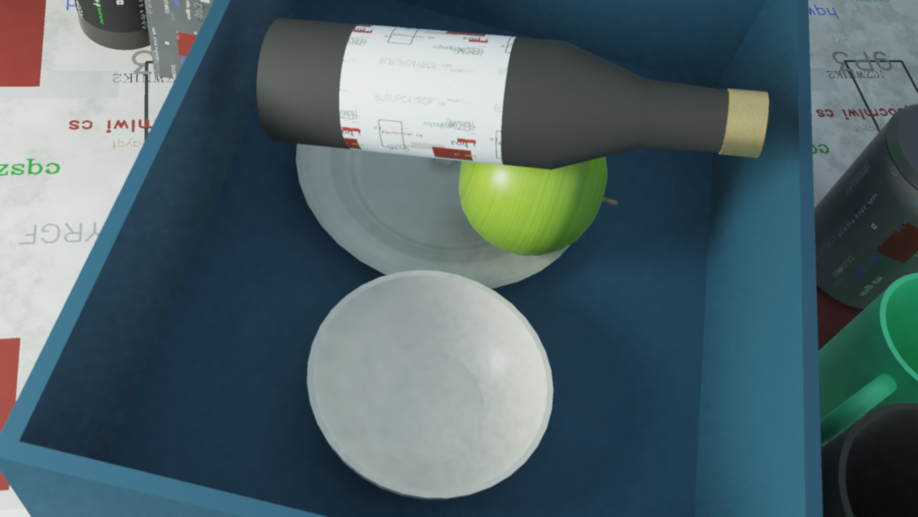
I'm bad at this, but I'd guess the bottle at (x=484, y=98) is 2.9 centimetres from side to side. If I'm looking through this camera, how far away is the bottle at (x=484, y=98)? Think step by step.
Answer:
Physical size ≈ 5.8 cm
Edges: (505, 164), (518, 38)
Apparent size = sqrt((518 - 505)^2 + (164 - 38)^2) = 127 px
Focal length ≈ 950 px
Distance = focal length * physical size / apparent size = 950 * 5.8 / 127 = 43.4 cm
